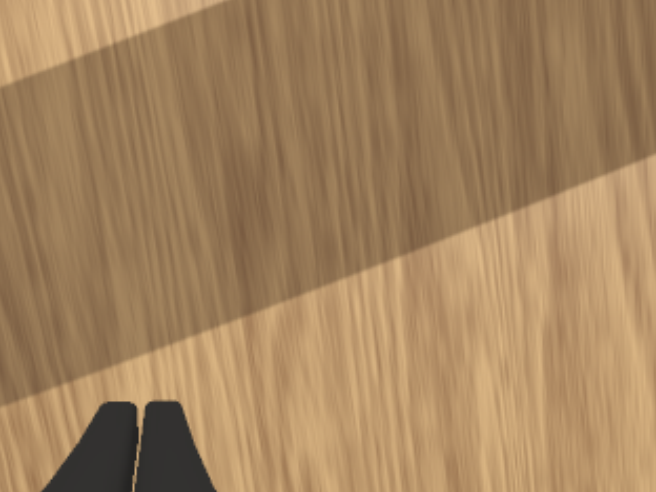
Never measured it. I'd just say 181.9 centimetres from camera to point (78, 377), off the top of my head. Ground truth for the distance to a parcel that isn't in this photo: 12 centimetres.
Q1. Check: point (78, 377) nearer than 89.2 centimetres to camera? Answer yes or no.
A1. Yes.

